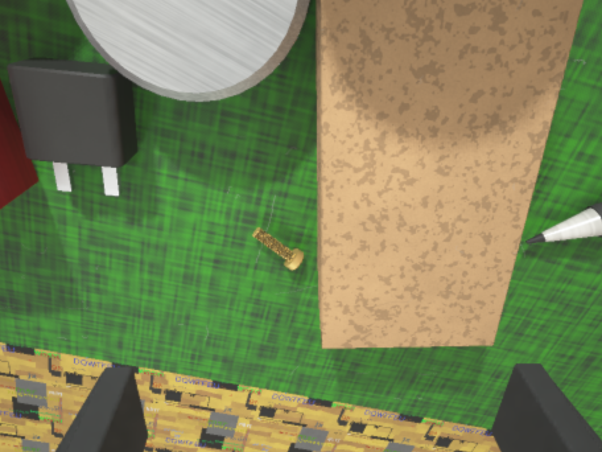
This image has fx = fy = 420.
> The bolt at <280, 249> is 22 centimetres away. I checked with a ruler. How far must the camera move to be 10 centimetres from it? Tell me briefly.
Going by the figure you gave, it's 12 centimetres.
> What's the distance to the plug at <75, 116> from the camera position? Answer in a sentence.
The distance from the camera to the plug at <75, 116> is 17 centimetres.
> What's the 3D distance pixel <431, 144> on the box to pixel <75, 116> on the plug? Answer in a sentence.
As the crow flies, pixel <431, 144> on the box to pixel <75, 116> on the plug is 14 centimetres.
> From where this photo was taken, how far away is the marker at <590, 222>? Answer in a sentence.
The z-distance from the camera to the marker at <590, 222> is 20.8 centimetres.
